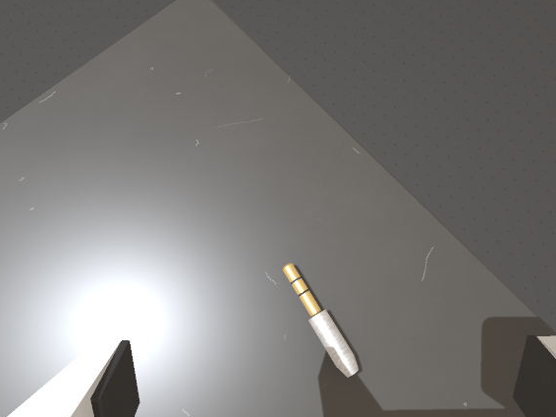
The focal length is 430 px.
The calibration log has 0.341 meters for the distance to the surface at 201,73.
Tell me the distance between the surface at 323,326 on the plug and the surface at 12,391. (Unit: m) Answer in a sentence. In the real scene, the surface at 323,326 on the plug and the surface at 12,391 are separated by 0.202 meters, point to point.
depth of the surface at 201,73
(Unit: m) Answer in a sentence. The distance between the lens and the surface at 201,73 is 0.341 meters.
